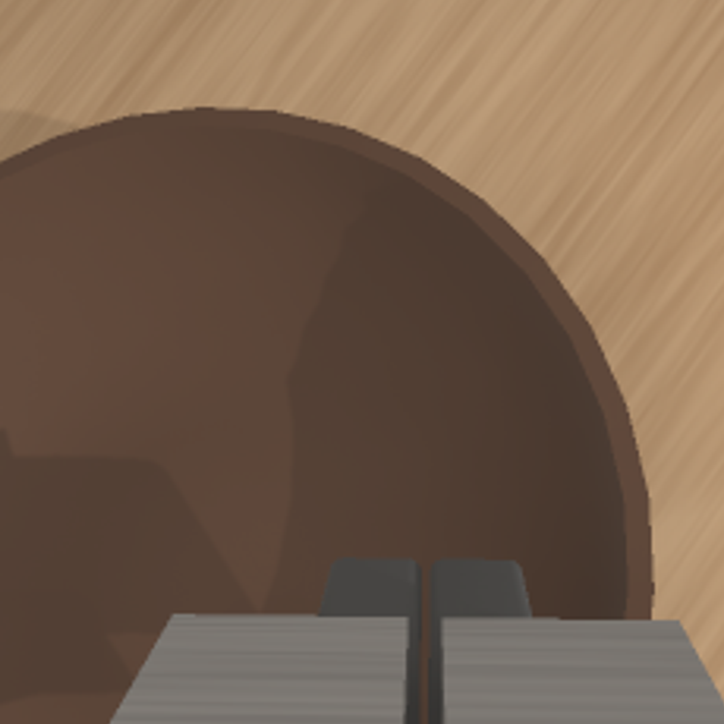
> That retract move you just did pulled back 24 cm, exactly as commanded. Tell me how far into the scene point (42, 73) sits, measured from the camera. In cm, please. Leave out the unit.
19.7
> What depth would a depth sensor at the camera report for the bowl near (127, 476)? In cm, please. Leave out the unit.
15.9
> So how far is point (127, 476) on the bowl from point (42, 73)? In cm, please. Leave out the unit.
8.7
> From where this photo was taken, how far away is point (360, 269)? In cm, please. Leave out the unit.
14.9
